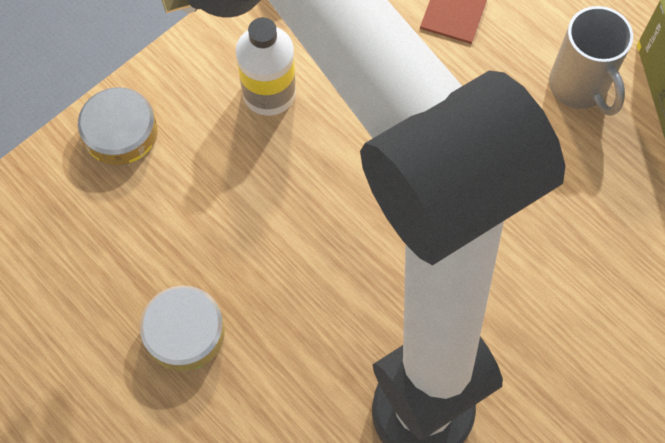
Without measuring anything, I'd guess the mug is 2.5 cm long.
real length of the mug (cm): 11.9
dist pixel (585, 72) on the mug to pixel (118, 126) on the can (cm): 51.7
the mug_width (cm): 6.9
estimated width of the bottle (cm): 6.1
